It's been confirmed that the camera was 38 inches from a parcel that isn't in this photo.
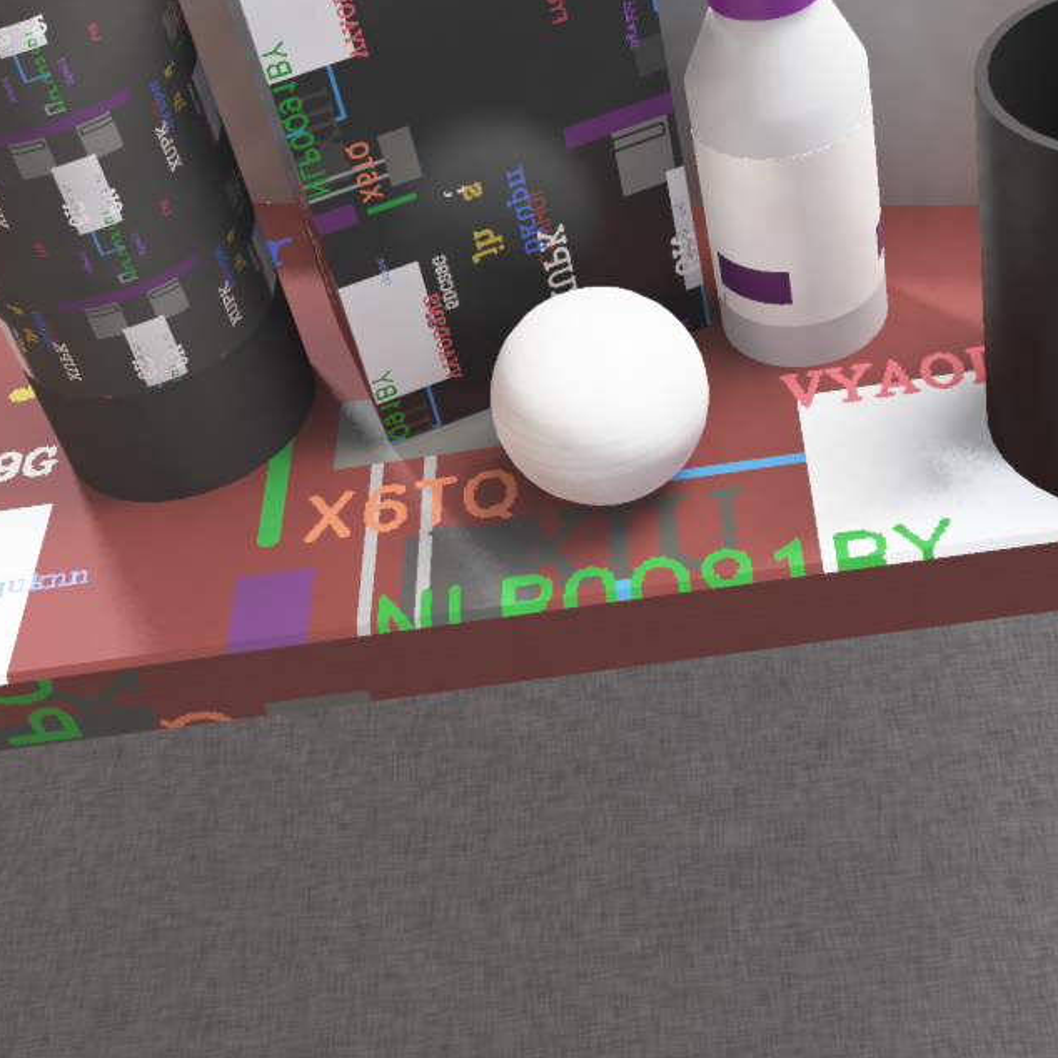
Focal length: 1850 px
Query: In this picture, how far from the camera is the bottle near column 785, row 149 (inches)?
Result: about 18.5 inches
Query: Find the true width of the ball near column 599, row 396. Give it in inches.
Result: about 2.2 inches
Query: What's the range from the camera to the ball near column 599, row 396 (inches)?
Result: about 17.9 inches
